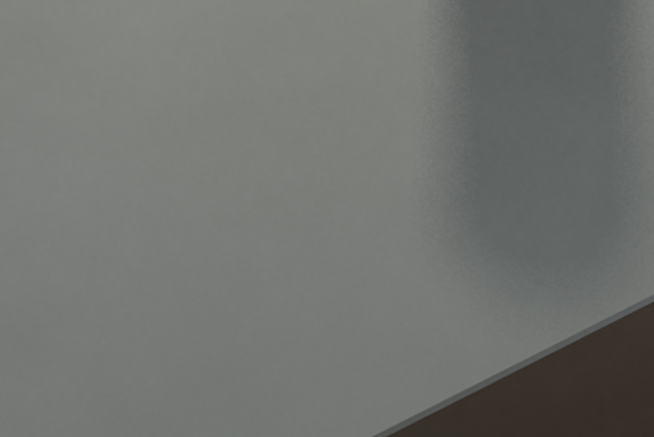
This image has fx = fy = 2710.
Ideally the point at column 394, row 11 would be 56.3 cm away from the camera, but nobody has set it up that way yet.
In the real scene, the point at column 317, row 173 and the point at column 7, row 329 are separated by 5.8 cm, point to point.
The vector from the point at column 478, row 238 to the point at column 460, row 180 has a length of 1.1 cm.
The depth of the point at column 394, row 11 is 47 cm.
